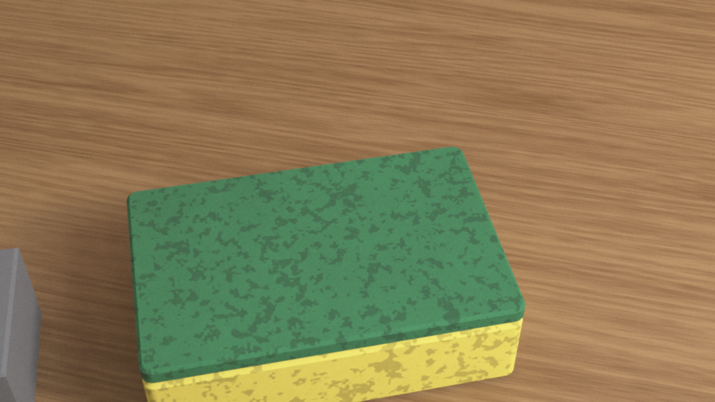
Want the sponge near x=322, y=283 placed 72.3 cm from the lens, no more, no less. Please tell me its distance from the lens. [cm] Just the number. 30
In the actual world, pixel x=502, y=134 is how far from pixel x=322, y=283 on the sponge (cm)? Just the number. 12.8
